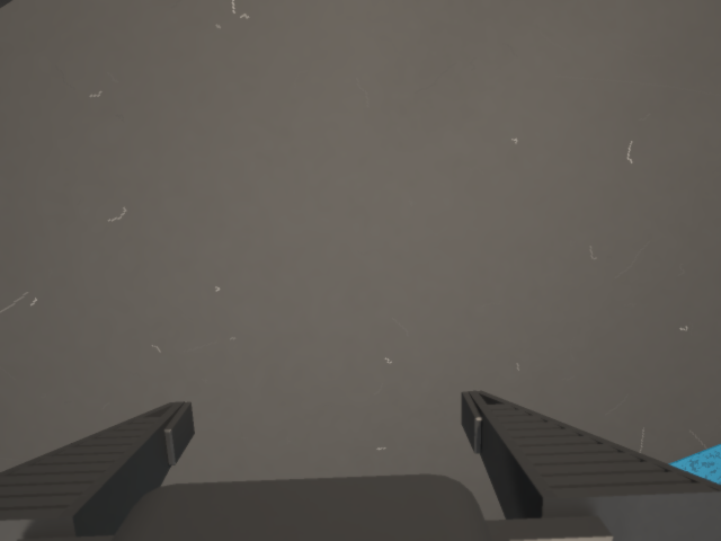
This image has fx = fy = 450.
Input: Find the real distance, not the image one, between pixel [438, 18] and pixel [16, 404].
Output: About 0.275 m apart.
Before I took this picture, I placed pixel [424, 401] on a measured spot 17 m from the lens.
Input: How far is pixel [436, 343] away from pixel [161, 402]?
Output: 0.142 m
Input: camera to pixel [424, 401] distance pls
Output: It looks closer to 0.232 m, so I'd double-check that 17 m.
